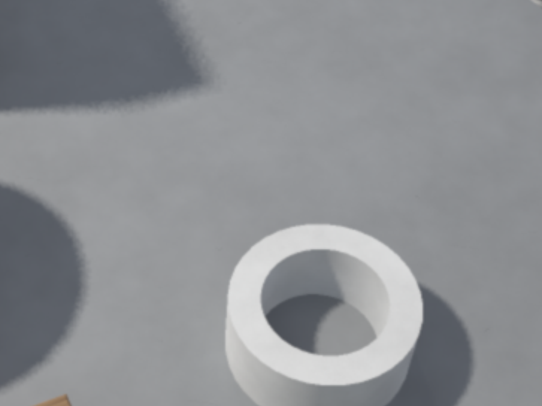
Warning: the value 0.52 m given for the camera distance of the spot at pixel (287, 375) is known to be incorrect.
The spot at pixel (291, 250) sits 0.691 m from the camera.
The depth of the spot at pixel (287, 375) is 0.635 m.
